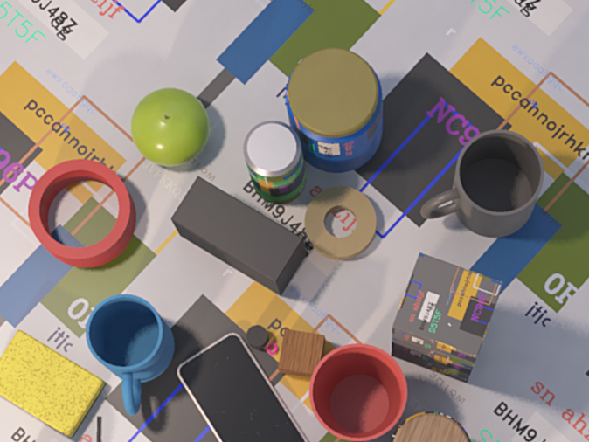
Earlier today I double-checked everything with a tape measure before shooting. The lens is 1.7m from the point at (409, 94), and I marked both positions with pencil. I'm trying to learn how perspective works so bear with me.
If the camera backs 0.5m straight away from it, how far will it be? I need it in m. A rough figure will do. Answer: 2.2
